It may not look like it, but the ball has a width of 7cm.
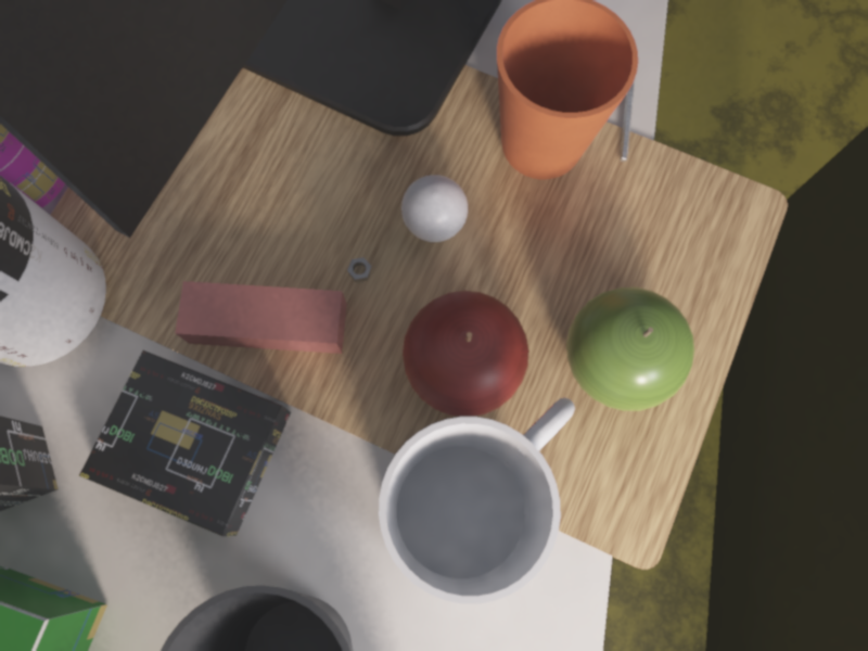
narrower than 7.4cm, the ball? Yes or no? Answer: Yes
